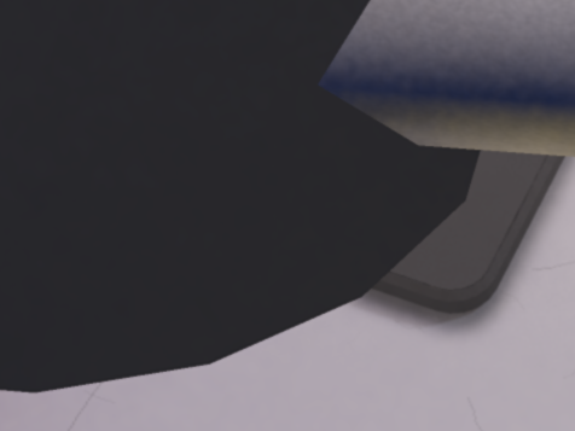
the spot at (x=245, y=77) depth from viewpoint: 49 centimeters
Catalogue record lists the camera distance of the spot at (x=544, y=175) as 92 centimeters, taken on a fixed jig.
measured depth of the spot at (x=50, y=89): 48 centimeters
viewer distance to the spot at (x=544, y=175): 92 centimeters
